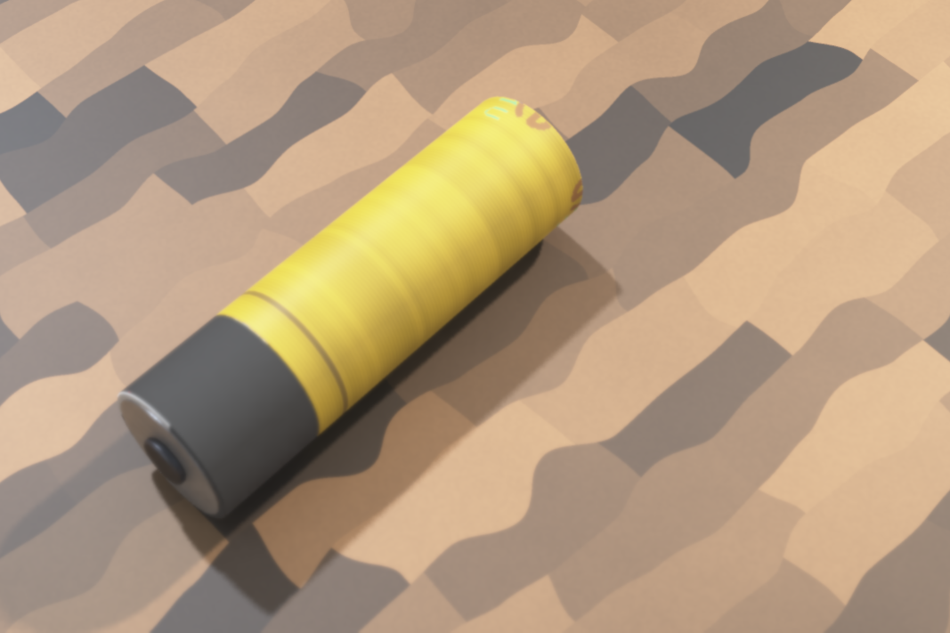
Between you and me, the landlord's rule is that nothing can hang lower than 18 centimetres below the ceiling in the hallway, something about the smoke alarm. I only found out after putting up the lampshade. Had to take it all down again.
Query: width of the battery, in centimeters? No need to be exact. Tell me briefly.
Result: The span of the battery from edge to edge is 2 centimetres.
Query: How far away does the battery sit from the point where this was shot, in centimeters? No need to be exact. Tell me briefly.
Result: The range from the camera to the battery is 20 centimetres.
